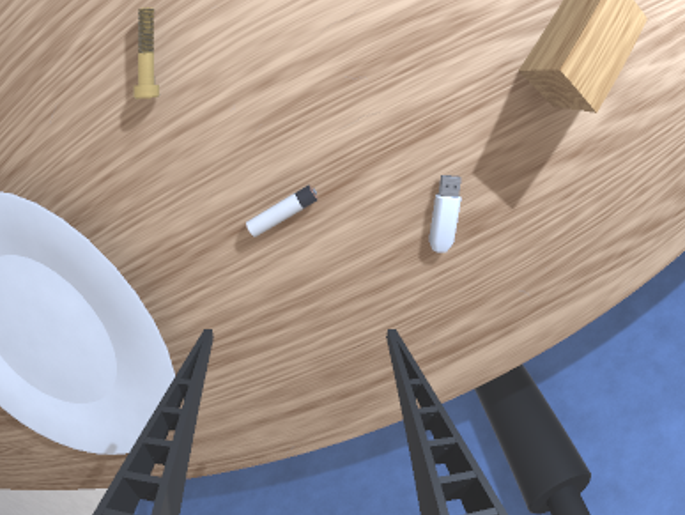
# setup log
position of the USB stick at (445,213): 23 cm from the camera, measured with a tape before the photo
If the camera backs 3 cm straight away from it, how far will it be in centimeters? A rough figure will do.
26
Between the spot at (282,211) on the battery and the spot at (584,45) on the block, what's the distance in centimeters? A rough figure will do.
19
